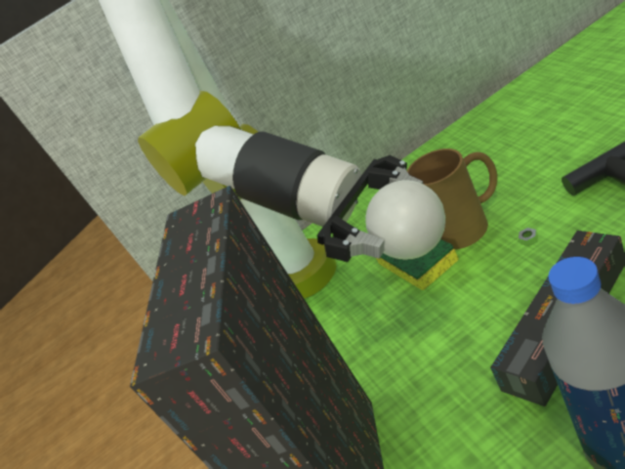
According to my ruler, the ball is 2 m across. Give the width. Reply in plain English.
Roughly 2 inches. The 2 m figure must have the wrong number or unit.
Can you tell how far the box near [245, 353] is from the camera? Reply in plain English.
16 inches from the camera.
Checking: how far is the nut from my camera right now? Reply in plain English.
29 inches or so.
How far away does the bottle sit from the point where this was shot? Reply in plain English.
Roughly 17 inches from the viewpoint.
